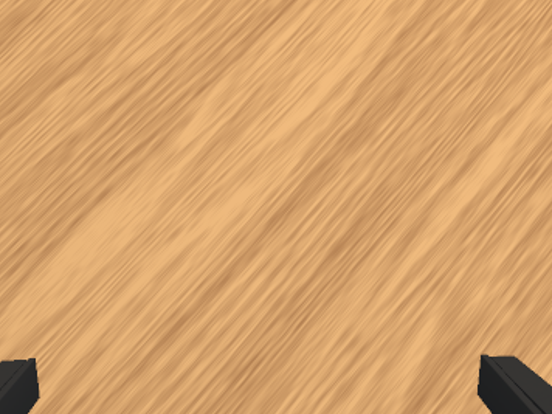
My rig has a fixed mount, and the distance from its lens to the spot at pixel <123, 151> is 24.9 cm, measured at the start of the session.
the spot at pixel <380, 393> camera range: 22.5 cm
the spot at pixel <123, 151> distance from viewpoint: 24.9 cm
